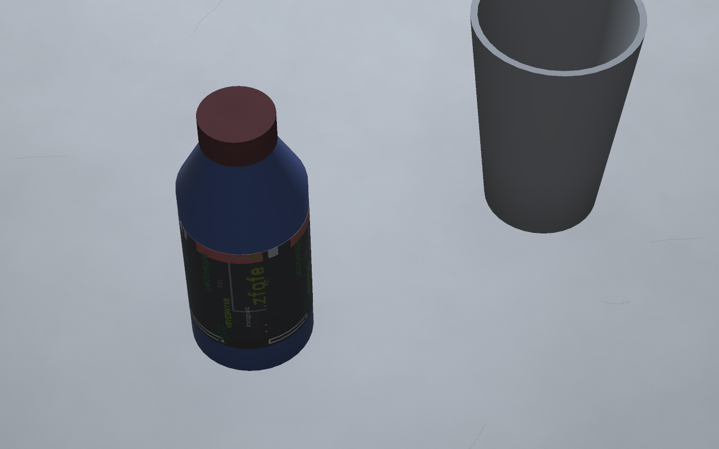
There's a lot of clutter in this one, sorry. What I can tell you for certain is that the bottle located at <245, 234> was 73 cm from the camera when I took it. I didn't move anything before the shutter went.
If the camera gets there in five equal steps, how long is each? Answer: 14.6 cm
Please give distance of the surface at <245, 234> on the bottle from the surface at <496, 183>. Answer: 15.8 cm
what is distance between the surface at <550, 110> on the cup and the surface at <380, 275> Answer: 12 cm
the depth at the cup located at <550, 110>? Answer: 77.8 cm
